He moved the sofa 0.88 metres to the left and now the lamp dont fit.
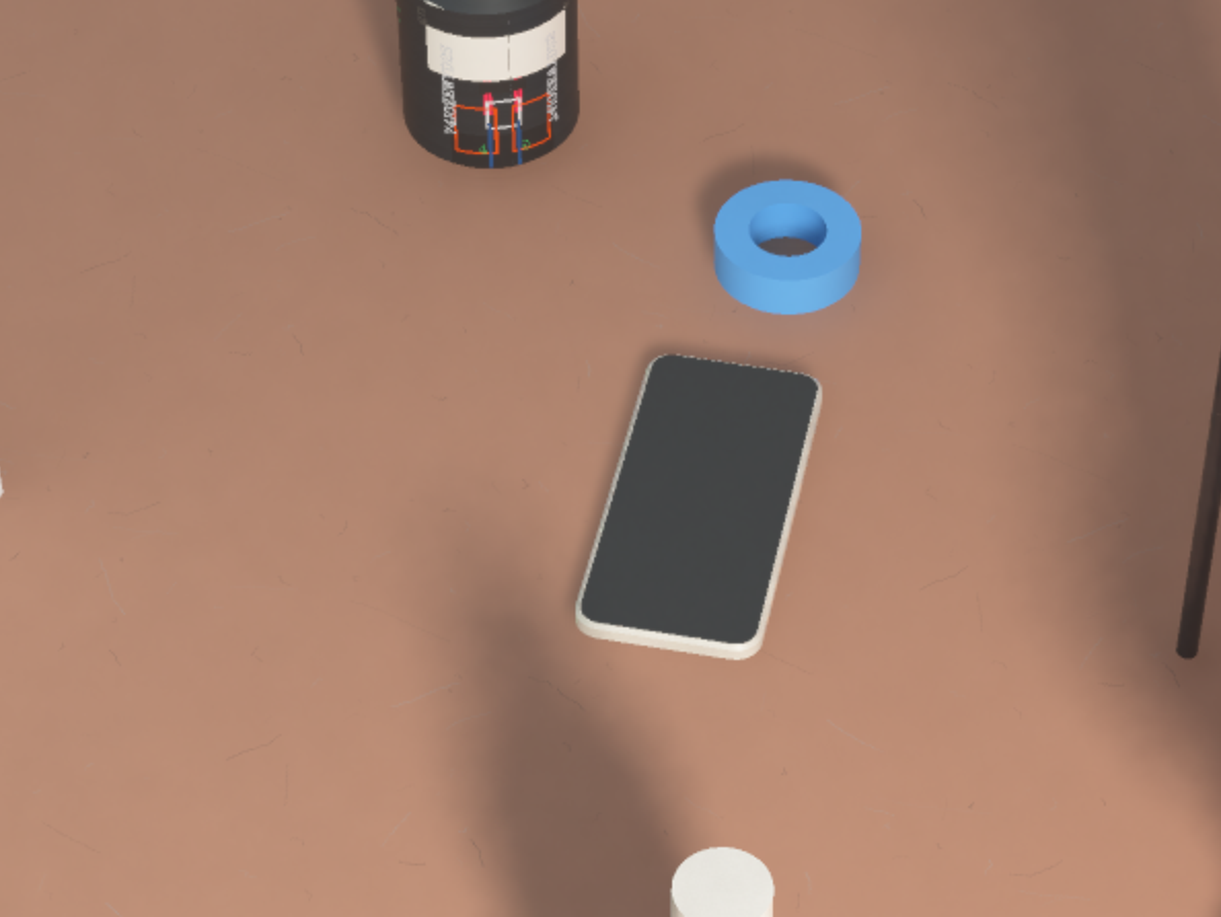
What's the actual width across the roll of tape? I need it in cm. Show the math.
Depth ≈ 150.4 cm
Edges: (714, 247), (860, 247)
Size in the image = 860 - 714 = 146 px
Focal length ≈ 3700 px
Real size = depth · size in the image / focal length = 150.4 · 146 / 3700 = 5.9 cm
